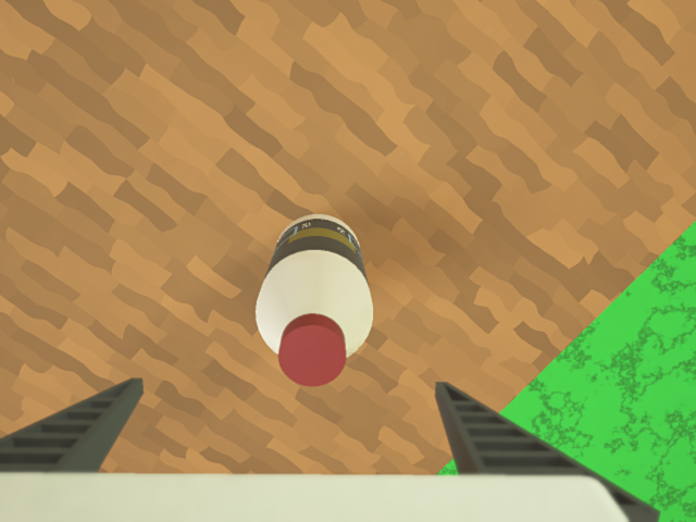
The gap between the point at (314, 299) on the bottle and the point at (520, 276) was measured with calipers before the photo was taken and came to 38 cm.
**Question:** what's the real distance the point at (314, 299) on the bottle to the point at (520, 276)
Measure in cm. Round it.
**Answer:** 38

